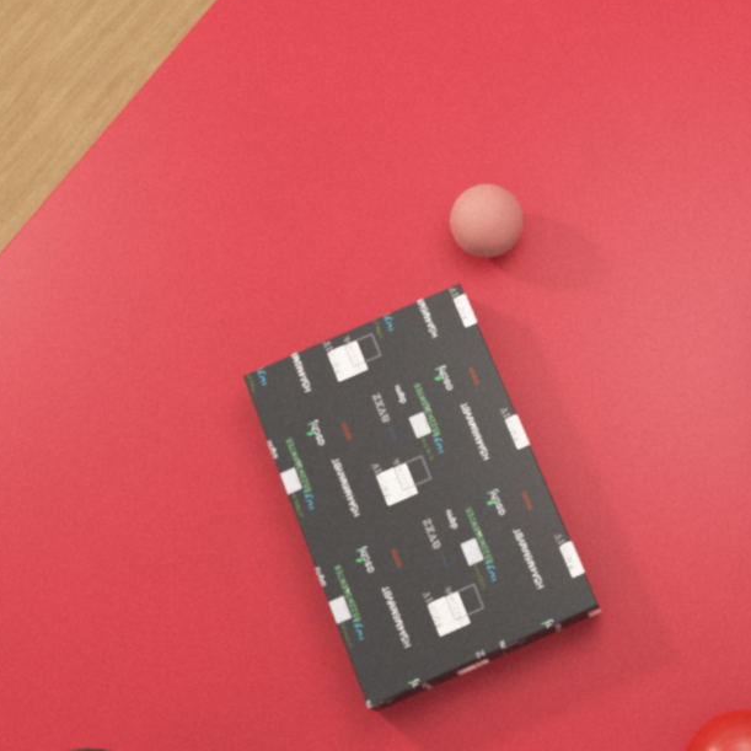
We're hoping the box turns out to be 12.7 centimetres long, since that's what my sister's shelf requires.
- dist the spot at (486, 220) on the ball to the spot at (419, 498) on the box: 16.3 centimetres
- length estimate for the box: 20.5 centimetres
